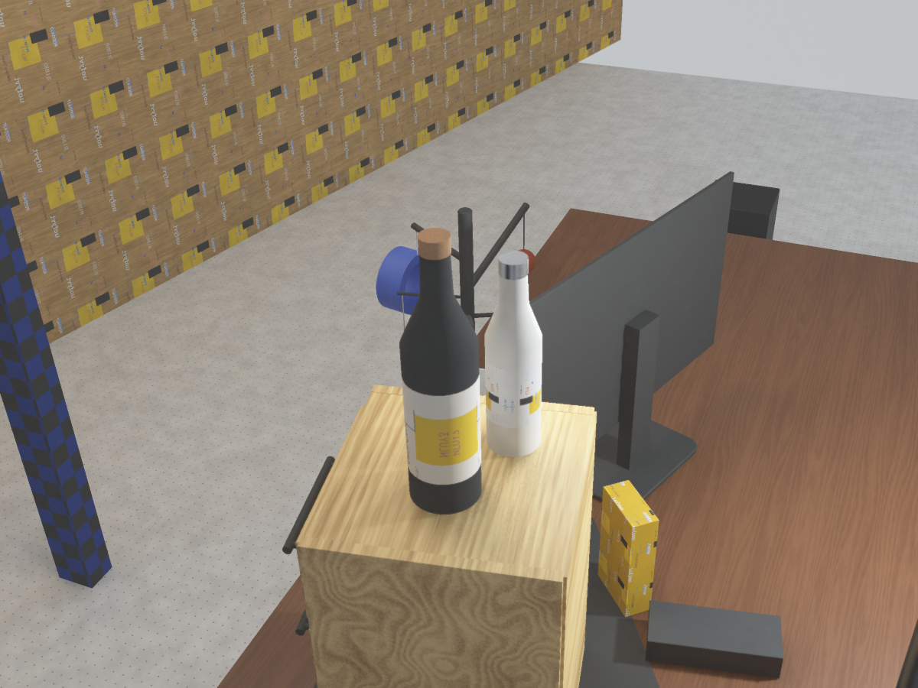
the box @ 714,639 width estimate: 8.1 cm
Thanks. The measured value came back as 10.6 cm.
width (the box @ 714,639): 10.6 cm
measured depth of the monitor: 211.1 cm
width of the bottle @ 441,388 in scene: 9.6 cm
